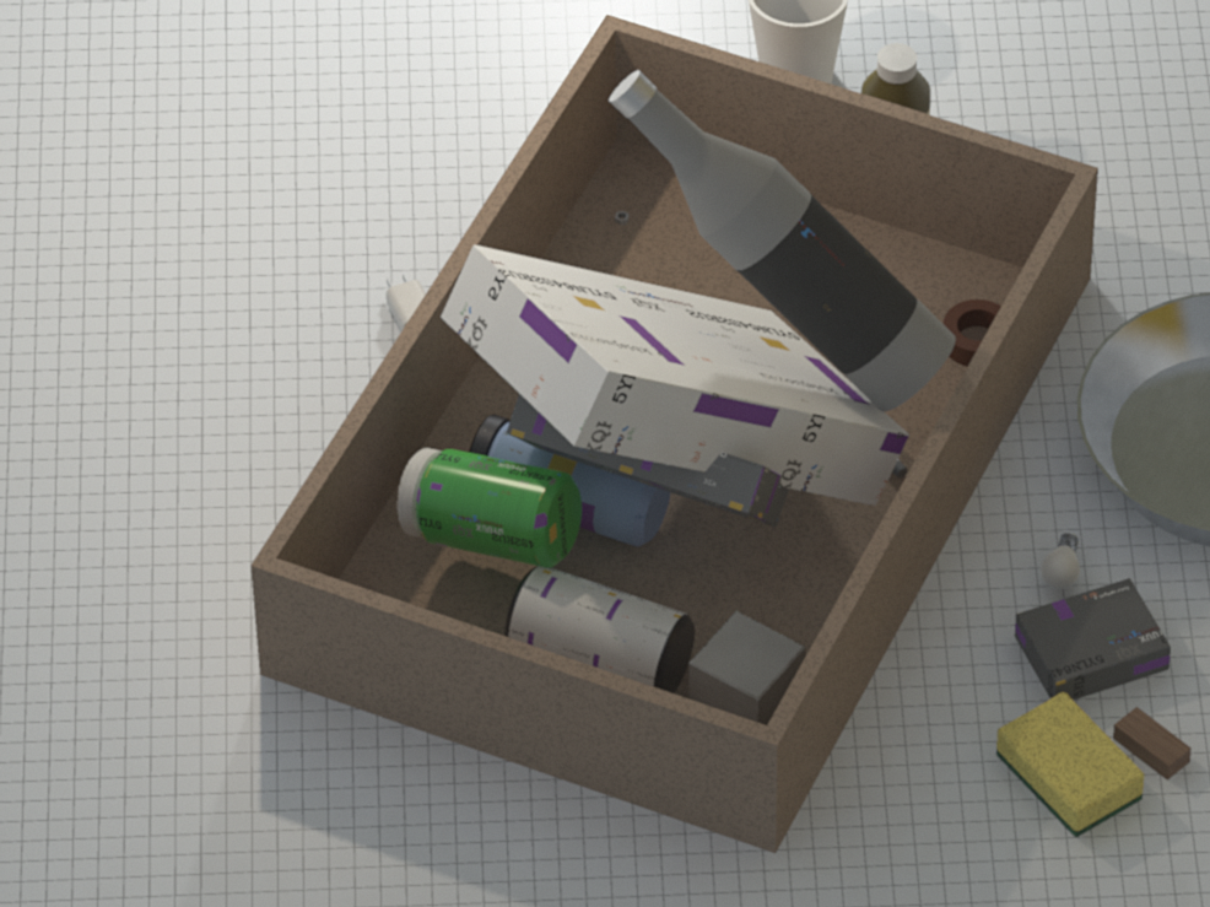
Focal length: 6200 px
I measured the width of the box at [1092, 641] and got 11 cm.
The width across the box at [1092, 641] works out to 11 cm.
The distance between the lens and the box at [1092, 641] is 503 cm.
